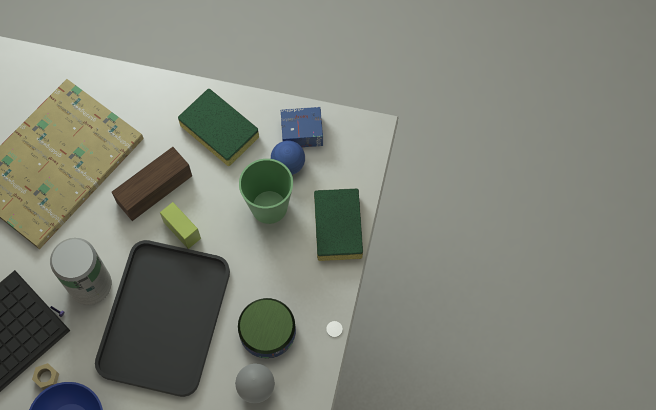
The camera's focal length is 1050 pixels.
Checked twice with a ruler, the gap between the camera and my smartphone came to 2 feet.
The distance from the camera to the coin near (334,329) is 5.2 feet.
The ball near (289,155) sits 5.3 feet from the camera.
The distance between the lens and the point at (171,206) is 5.3 feet.
